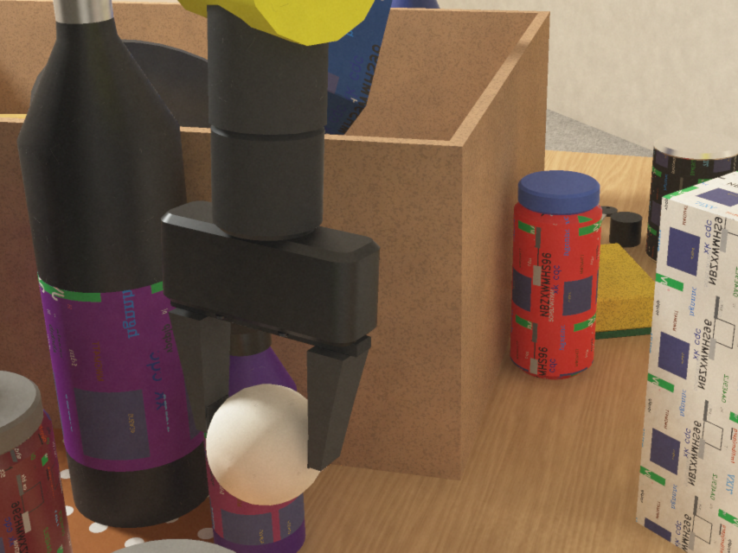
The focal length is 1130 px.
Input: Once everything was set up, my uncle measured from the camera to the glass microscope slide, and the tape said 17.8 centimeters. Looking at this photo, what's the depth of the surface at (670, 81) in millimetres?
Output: around 3966 mm
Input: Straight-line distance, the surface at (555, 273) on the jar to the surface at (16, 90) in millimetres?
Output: around 626 mm
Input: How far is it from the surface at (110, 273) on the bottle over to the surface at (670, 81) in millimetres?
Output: around 3627 mm
